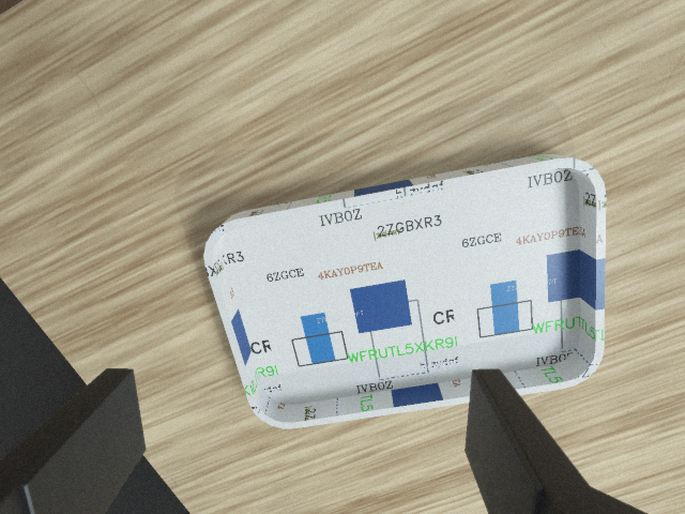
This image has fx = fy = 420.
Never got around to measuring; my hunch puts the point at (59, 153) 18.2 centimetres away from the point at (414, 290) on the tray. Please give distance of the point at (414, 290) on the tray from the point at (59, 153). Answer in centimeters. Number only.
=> 21.8
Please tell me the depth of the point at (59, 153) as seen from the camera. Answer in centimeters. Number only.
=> 23.4
